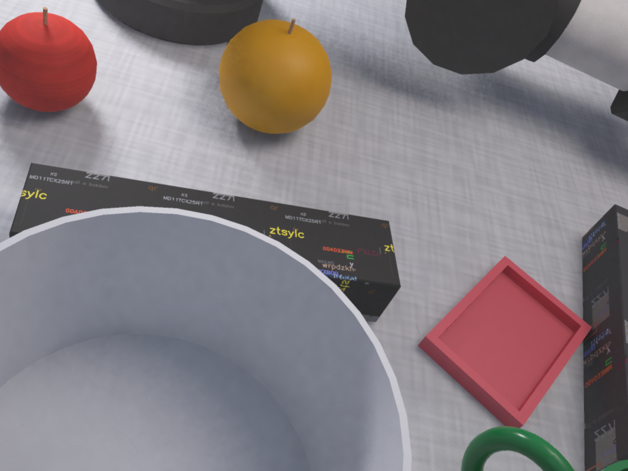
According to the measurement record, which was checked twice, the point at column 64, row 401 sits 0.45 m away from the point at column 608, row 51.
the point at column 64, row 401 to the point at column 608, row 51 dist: 0.45 m
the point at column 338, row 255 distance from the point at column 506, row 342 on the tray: 0.13 m
